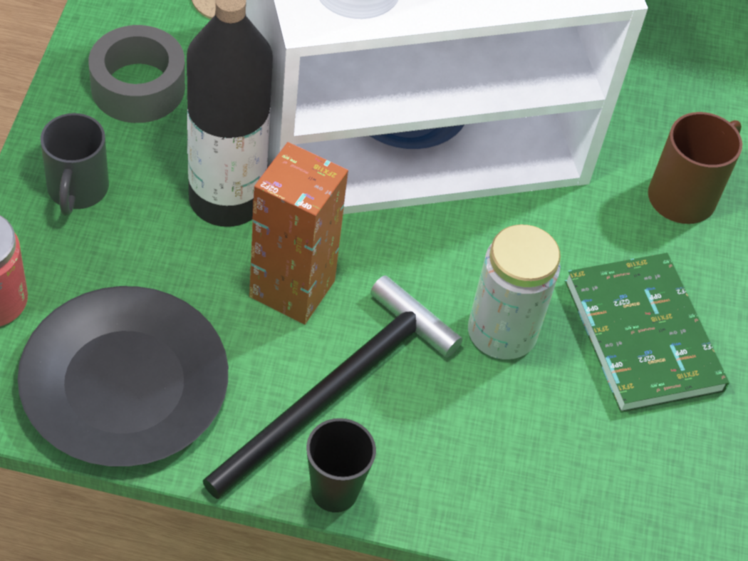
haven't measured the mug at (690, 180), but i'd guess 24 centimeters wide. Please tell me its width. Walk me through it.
Distance from the camera ≈ 168.0 cm
Edge pixels: (661, 153), (728, 179)
Apparent size = √((728 - 661)² + (179 - 153)²) = 72 px
Focal length ≈ 1520 px
Physical size = distance from the camera × apparent size / focal length = 168.0 × 72 / 1520 = 8.0 cm
